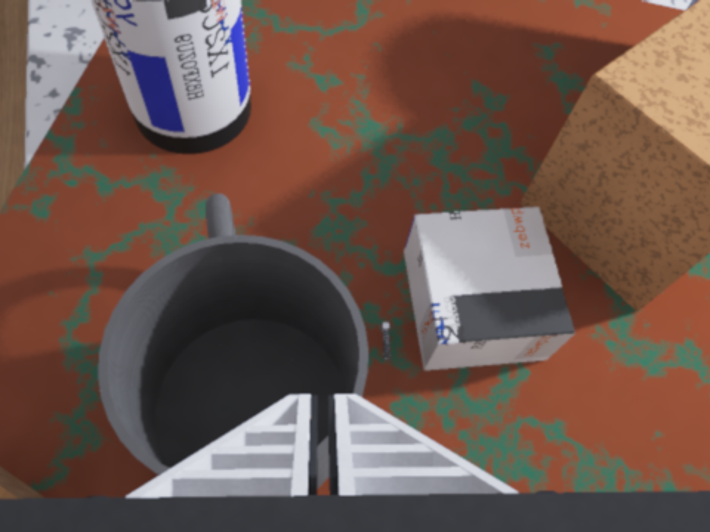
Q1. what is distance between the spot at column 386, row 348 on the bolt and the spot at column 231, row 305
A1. 74 mm

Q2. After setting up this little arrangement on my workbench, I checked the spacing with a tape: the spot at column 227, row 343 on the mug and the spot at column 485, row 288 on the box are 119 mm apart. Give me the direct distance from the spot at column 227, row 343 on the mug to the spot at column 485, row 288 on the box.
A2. 119 mm

